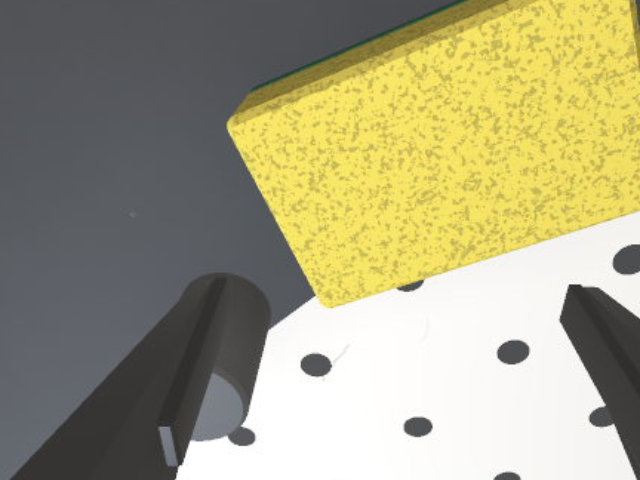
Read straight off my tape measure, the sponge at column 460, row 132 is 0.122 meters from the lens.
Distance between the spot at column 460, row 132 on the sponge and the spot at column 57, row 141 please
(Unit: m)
0.121 meters.
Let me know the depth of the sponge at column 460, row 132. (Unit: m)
0.122 meters.
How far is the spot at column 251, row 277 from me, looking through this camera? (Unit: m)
0.185 meters.
